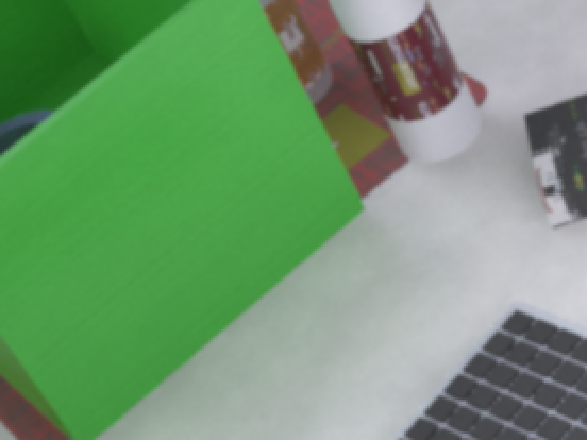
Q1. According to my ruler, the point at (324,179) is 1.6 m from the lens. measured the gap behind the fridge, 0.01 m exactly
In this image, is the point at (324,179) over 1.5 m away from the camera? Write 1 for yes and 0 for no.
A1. 1

